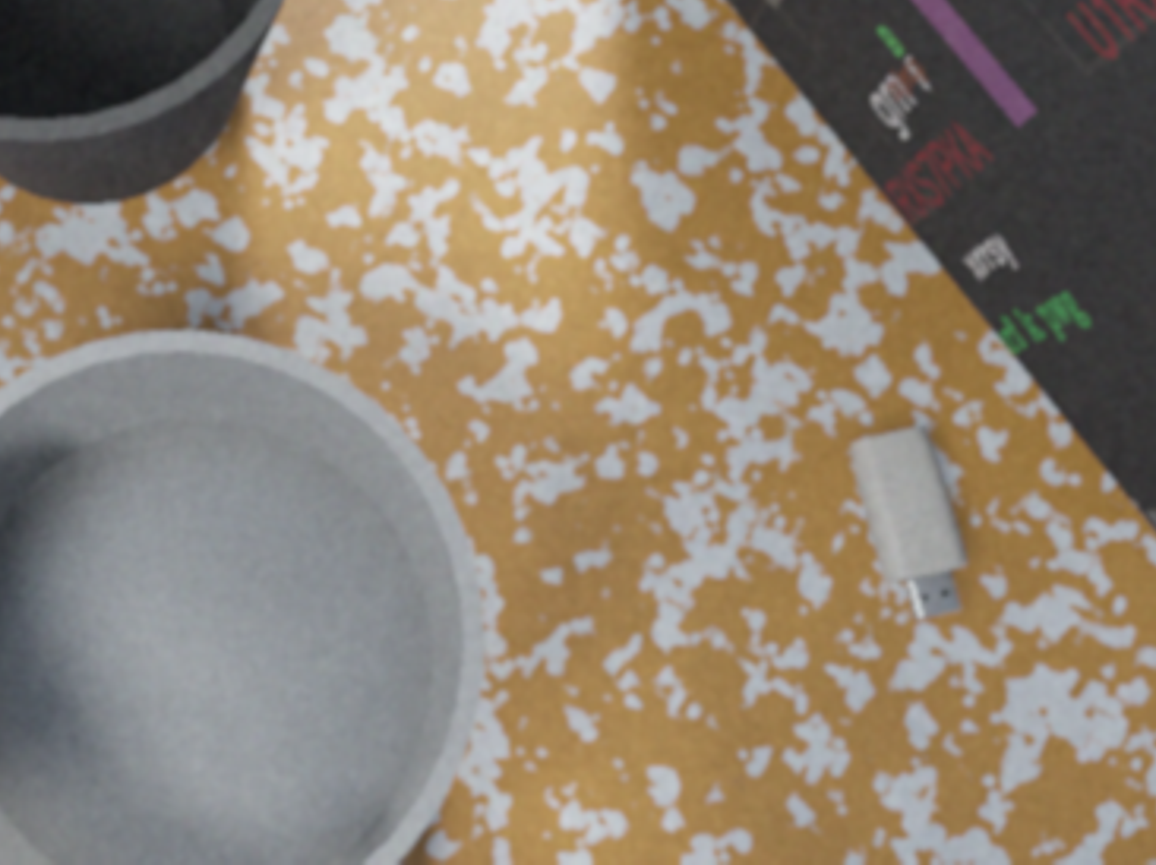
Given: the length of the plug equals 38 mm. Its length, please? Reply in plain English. No need to estimate: it's 38 mm.
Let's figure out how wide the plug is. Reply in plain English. 17 mm
